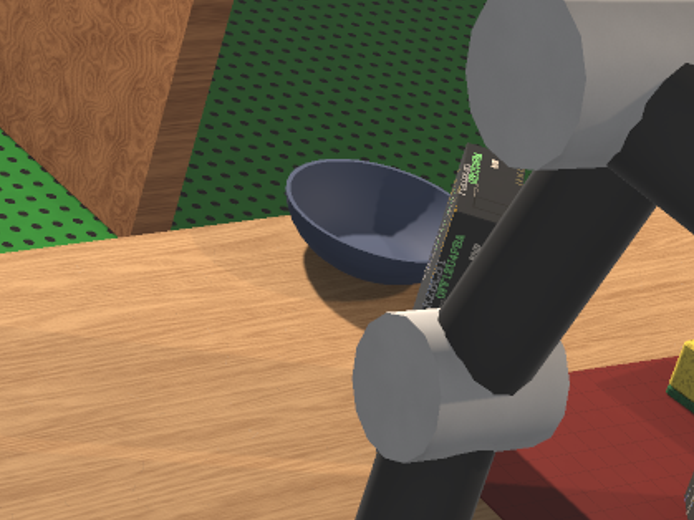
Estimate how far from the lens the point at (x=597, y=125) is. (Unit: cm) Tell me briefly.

Along the camera's viewing axis, the point at (x=597, y=125) is 96.4 centimeters out.

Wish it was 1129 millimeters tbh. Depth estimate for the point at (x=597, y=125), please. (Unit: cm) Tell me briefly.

Measured from the camera, the point at (x=597, y=125) is 96.4 centimeters away.

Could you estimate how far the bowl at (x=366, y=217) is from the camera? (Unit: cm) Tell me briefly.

The bowl at (x=366, y=217) sits 178.9 centimeters from the camera.

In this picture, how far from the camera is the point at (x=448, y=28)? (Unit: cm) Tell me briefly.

Relative to the camera, the point at (x=448, y=28) sits at a depth of 450 centimeters.

